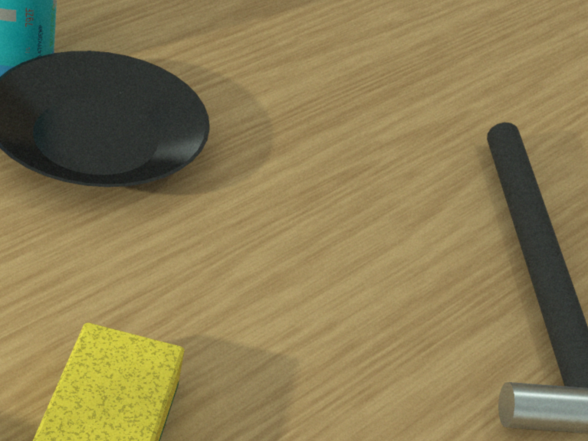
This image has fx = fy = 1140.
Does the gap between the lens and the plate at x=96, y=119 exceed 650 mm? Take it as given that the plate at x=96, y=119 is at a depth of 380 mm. no
